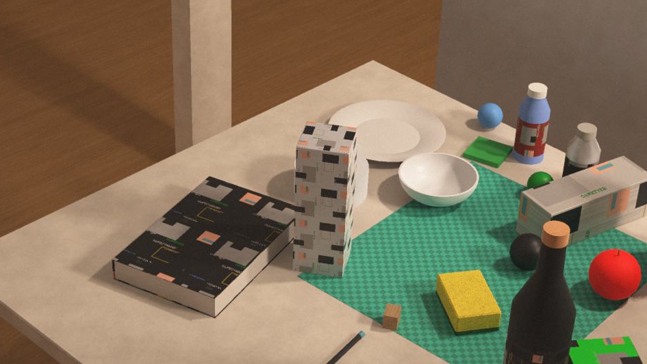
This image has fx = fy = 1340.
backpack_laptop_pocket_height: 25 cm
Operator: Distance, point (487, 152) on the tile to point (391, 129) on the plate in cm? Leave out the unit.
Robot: 17
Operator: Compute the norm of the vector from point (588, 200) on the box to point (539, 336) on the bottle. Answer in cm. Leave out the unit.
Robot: 47
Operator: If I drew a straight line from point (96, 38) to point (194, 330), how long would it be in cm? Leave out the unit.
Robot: 256
